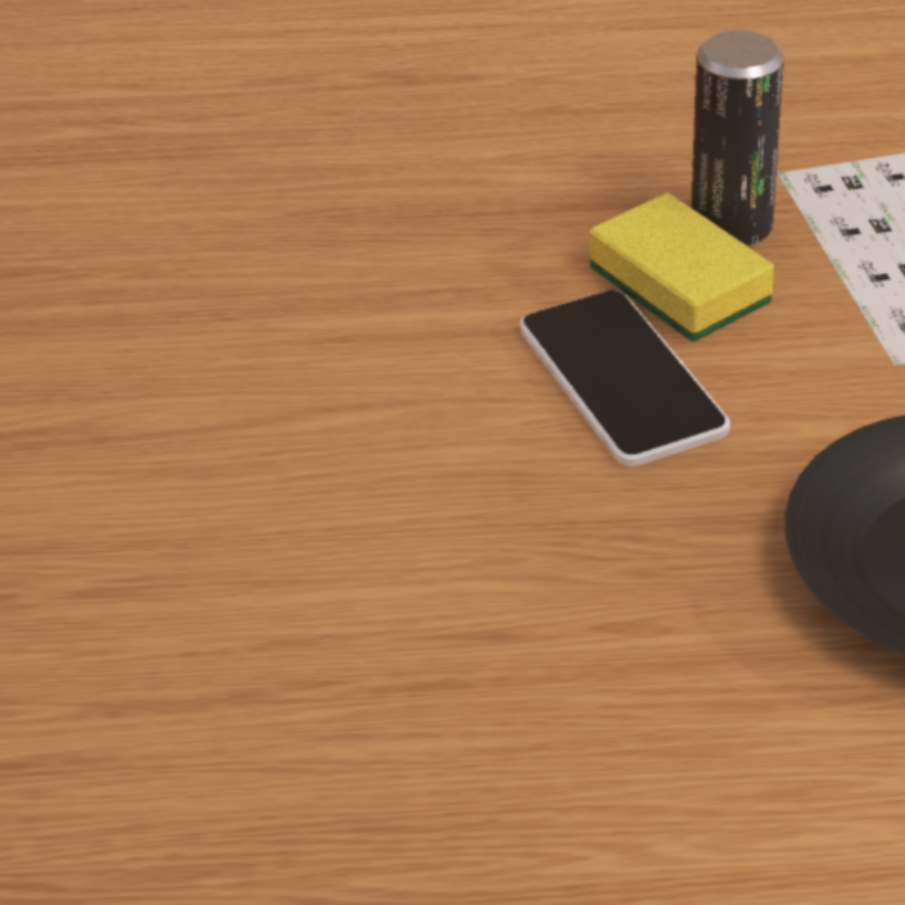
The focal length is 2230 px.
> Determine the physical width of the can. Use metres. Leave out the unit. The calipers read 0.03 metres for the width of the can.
0.03
